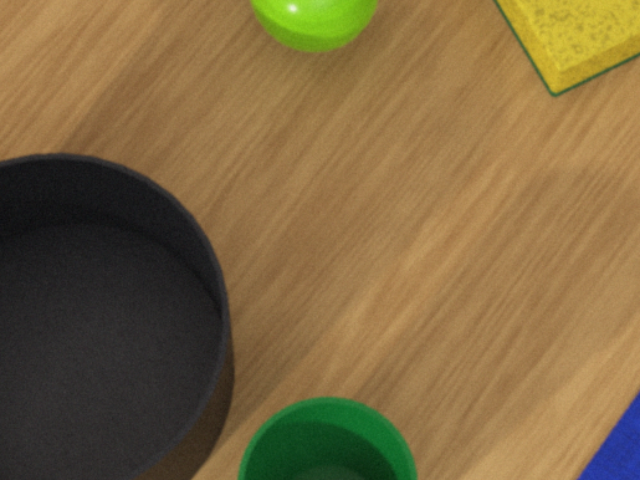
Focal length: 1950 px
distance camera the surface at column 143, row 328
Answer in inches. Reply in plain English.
Estimated at 39.8 inches.
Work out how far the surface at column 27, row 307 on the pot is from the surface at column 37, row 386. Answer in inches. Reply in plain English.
About 1.7 inches apart.
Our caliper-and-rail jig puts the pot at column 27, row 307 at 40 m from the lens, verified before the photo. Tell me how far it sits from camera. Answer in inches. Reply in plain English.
That 40 m doesn't fit this picture. I'd estimate 40 inches.
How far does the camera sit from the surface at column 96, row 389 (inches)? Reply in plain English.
Looks like 39.4 inches.
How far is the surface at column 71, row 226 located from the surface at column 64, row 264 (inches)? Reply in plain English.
Straight line: 0.8 inches.
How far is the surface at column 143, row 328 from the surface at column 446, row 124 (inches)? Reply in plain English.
Around 7.7 inches.
